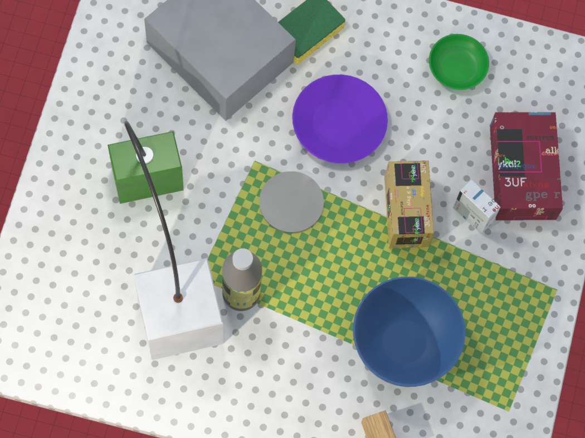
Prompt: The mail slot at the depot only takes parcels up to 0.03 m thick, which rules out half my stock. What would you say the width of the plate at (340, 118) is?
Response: 0.16 m

